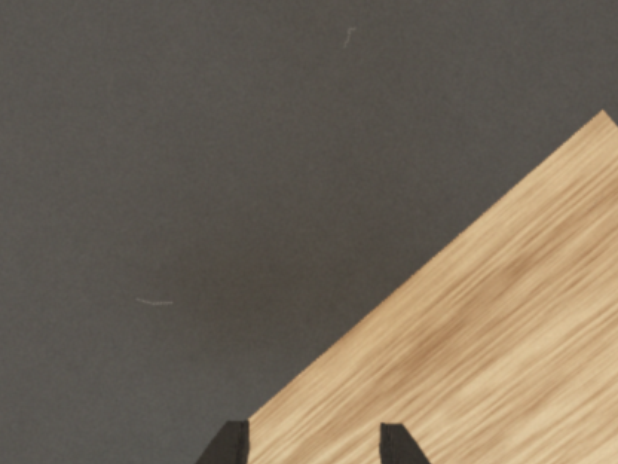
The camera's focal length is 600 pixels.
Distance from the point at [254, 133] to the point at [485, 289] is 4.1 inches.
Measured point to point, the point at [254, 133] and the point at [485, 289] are 4.1 inches apart.
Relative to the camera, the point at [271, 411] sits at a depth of 9.7 inches.
